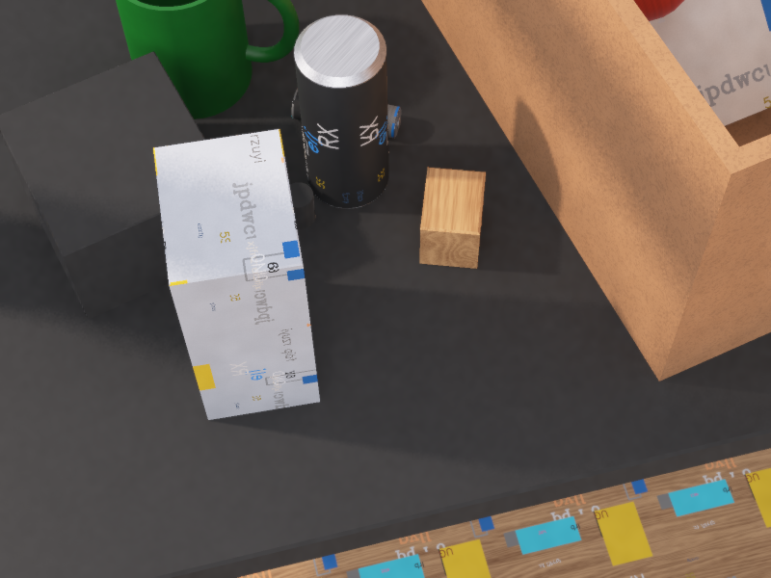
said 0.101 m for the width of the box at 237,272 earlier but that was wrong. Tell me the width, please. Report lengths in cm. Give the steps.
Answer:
Depth ~ 71.3 cm
Edge pixels: (169, 285), (303, 265)
Span in pixels = sqrt((303 - 169)**2 + (285 - 265)**2) = 135 px
Focal length ~ 1430 px
Physical span = depth * span in pixels / focal length = 71.3 * 135 / 1430 = 6.7 cm
